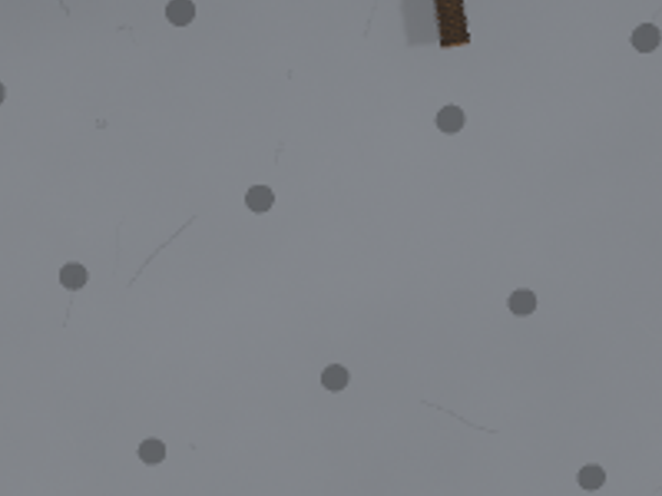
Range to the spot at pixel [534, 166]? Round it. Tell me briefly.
It's about 25 centimetres away.

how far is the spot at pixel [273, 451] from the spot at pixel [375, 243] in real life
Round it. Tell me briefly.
roughly 5 centimetres

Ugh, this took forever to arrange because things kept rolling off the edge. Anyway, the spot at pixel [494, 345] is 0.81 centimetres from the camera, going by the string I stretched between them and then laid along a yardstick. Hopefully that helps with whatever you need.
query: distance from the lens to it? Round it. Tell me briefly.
About 26 centimetres, going by the photo. Is 0.81 centimetres a typo?

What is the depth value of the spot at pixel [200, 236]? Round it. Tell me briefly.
That's 24 centimetres.

